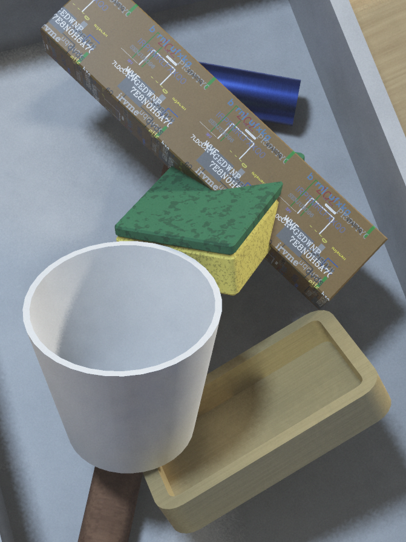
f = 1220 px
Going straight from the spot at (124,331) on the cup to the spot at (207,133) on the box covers 4 inches.
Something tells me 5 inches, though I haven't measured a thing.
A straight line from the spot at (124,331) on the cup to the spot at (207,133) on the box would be 4 inches long.
